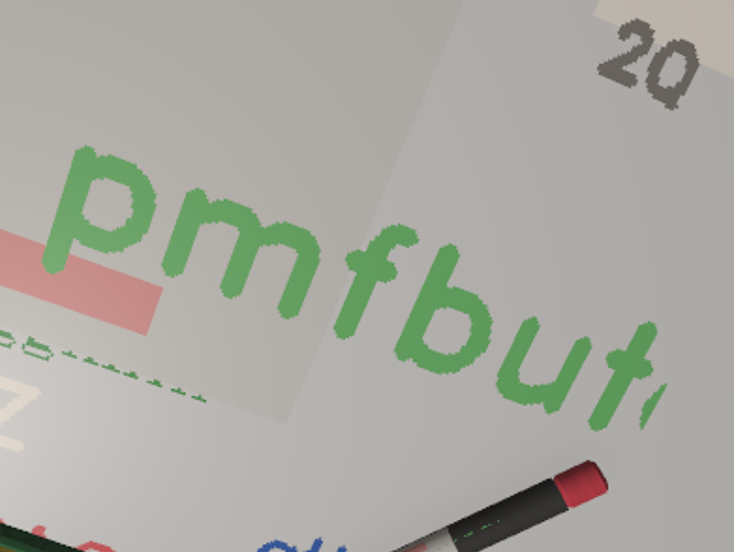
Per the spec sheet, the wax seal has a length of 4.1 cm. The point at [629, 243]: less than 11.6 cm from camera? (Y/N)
N

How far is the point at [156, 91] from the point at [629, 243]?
10.6 cm

